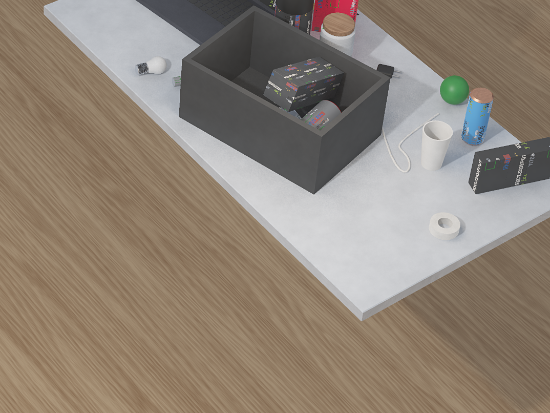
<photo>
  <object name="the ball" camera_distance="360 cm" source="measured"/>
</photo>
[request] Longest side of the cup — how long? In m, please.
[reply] roughly 0.1 m
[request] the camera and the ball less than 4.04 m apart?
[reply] yep
